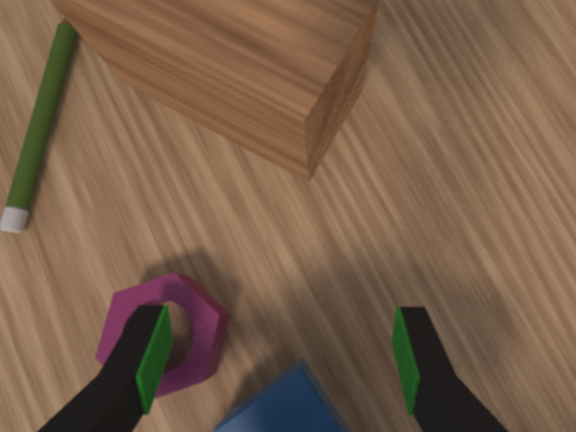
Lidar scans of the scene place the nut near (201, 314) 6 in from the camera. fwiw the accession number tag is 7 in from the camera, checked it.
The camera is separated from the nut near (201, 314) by 6 in.
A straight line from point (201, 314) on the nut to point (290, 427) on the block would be 2 in long.
